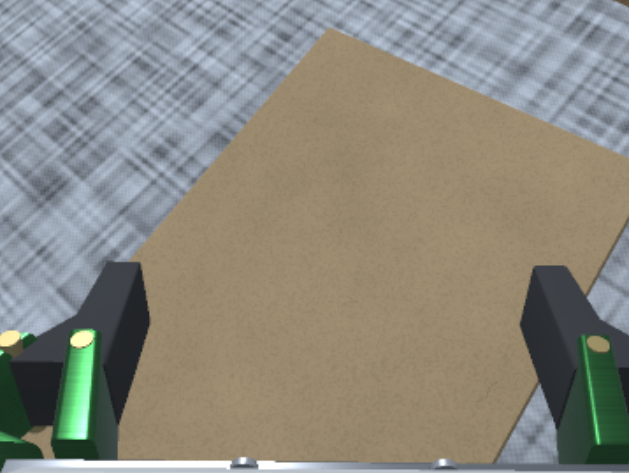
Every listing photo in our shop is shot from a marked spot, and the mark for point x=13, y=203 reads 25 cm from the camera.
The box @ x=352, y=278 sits 16 cm from the camera.
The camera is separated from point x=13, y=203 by 25 cm.
